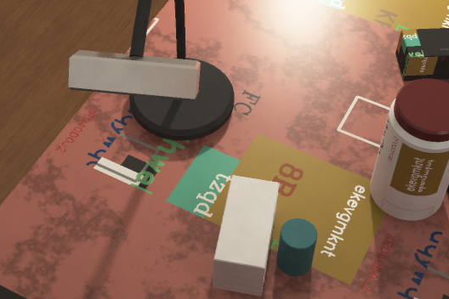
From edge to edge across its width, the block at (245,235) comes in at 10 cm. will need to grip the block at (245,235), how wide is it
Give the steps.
Physical size ~ 10.0 cm (from the question)
There's nothing to calculate: the width is 10.0 cm.
